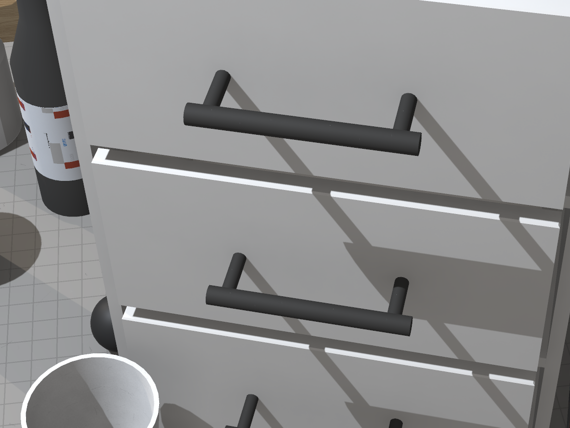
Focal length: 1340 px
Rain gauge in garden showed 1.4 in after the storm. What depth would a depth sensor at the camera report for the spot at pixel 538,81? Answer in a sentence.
The distance from the camera to the spot at pixel 538,81 is 24.2 in.
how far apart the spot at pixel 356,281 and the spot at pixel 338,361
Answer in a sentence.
Taking depth into account, the spot at pixel 356,281 and the spot at pixel 338,361 are 3 in apart.
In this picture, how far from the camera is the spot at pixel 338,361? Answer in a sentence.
The depth at the spot at pixel 338,361 is 31.6 in.
